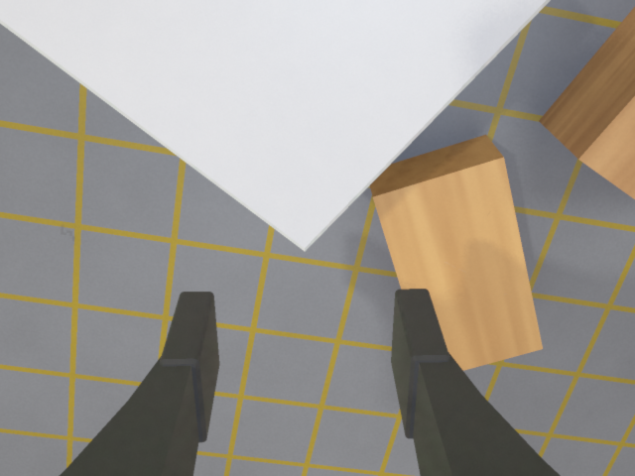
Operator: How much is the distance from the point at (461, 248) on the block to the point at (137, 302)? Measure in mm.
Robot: approx. 87 mm
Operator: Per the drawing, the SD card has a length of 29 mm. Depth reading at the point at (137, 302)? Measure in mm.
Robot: approx. 182 mm
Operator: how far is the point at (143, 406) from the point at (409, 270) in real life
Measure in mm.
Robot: approx. 92 mm
